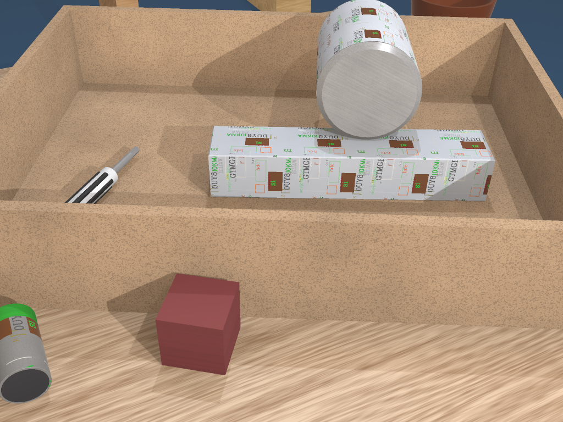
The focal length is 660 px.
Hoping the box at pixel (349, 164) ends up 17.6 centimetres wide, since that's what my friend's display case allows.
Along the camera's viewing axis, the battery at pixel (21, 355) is 33.9 centimetres out.
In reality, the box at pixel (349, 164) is 4.4 centimetres wide.
